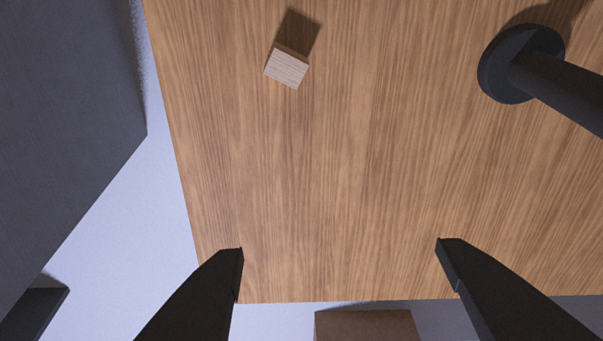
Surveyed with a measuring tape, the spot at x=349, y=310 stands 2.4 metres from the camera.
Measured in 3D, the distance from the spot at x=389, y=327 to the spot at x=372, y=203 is 1.94 metres.
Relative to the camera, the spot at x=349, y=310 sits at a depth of 2.4 metres.
